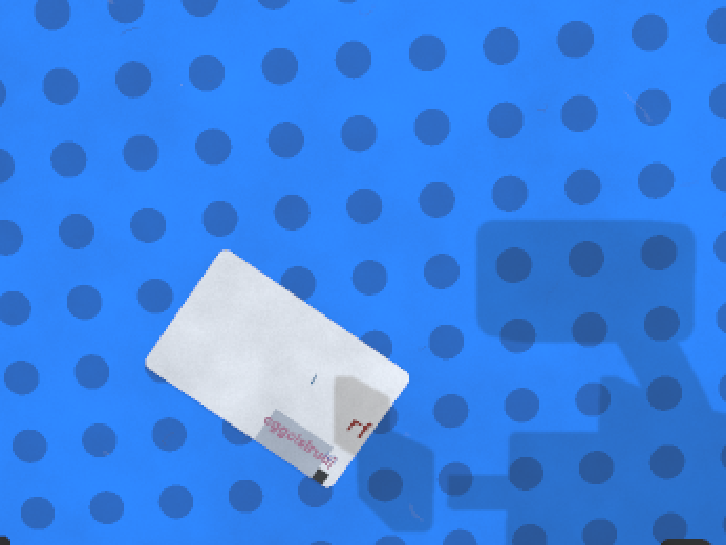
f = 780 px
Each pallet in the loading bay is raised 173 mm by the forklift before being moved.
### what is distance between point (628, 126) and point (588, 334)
78 mm

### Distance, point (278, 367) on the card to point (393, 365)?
43 mm

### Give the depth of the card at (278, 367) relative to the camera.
295 mm

